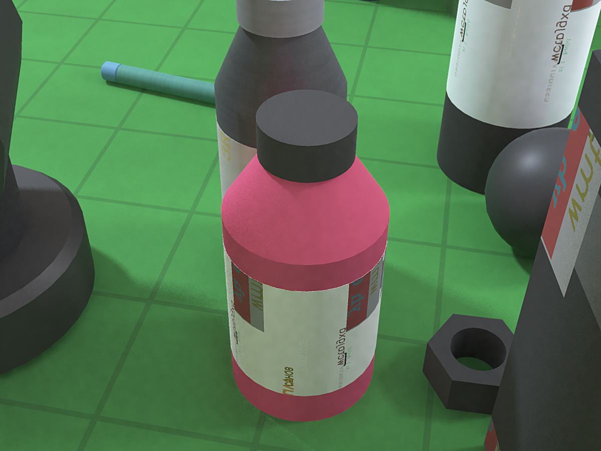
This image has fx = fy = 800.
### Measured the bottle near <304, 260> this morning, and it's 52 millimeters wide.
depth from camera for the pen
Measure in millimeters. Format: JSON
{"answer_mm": 450}

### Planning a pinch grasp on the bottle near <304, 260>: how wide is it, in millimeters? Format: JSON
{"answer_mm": 52}

